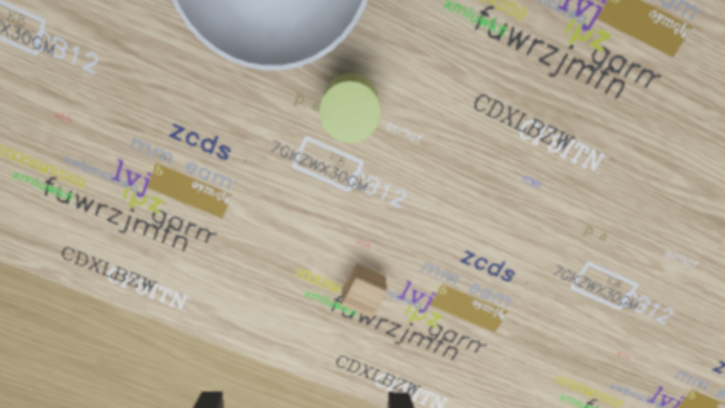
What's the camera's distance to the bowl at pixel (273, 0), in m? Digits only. 0.392
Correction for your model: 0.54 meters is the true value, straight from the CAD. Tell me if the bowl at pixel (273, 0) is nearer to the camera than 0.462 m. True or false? false
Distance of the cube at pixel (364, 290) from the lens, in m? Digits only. 0.611
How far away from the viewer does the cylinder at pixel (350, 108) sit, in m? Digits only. 0.513
